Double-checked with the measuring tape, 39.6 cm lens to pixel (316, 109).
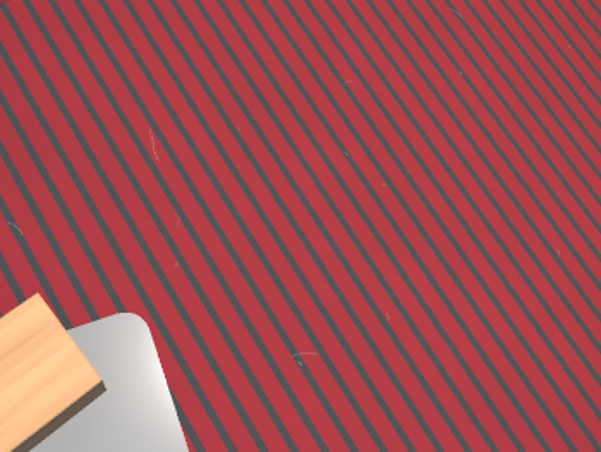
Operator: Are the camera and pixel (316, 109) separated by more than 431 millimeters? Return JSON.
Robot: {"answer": false}
